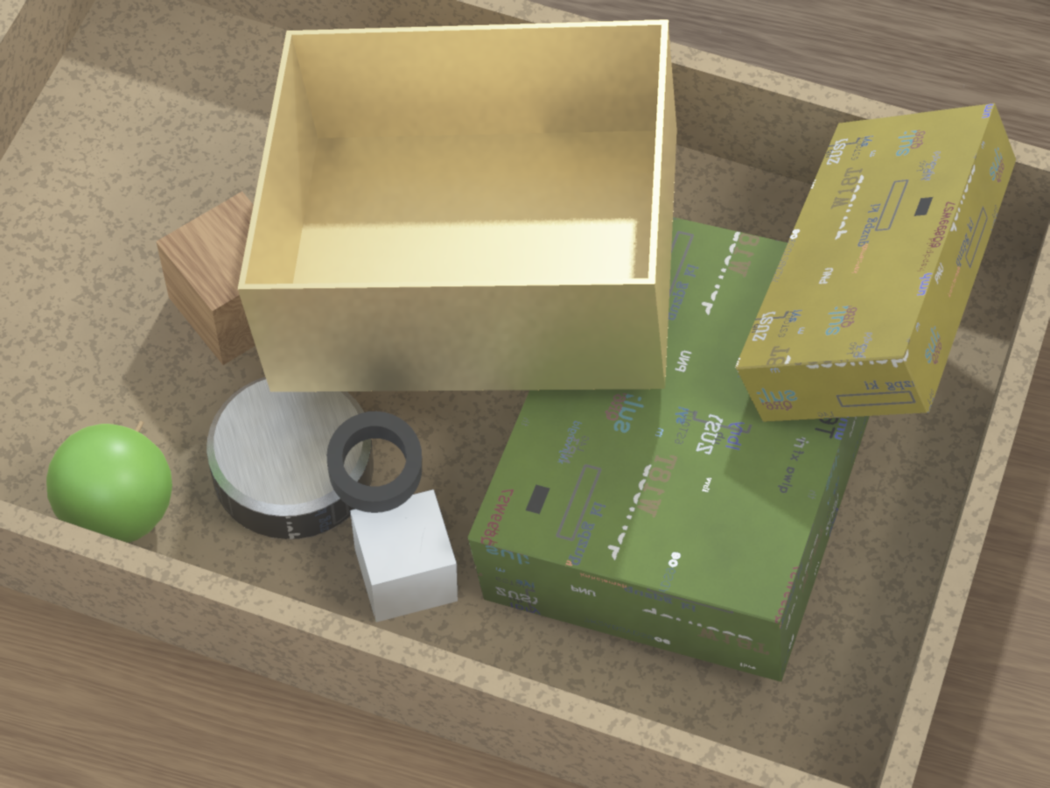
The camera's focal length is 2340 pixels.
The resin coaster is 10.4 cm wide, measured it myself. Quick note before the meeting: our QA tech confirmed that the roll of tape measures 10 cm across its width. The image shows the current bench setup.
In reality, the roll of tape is 10 cm wide.
